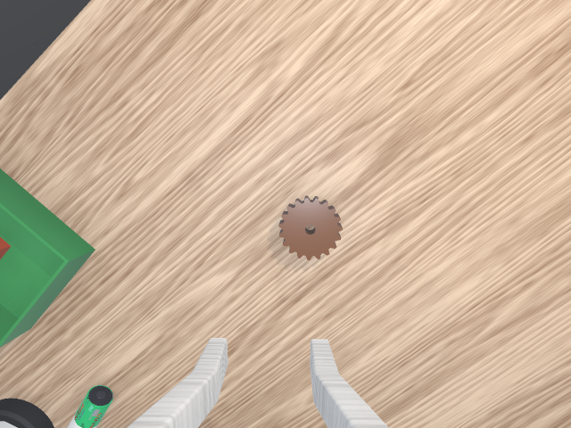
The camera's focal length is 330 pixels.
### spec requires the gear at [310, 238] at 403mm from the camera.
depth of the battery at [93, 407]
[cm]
That's 33 cm.

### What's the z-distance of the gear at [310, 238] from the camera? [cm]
Looks like 29.5 cm.

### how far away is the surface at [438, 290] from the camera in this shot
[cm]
31.6 cm.

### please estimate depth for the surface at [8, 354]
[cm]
The depth is 35.6 cm.

